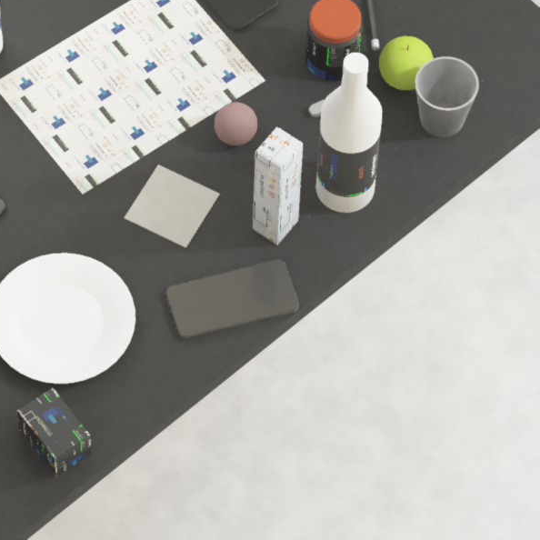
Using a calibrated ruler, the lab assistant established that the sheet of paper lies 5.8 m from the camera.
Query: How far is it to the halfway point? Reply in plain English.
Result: It works out to 2.9 m.
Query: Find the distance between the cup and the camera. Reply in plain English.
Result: The camera is 5.74 m from the cup.
